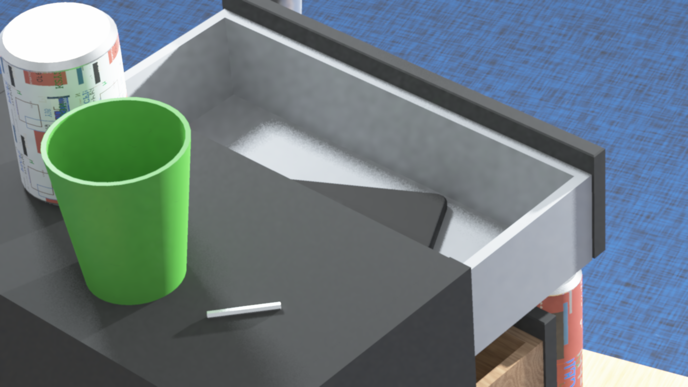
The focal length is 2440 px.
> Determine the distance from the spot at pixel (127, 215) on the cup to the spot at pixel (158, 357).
about 0.09 m
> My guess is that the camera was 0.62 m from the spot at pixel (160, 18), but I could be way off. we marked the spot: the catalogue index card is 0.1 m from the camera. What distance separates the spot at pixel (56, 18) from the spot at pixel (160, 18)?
about 2.46 m
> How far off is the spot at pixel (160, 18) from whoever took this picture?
about 3.96 m
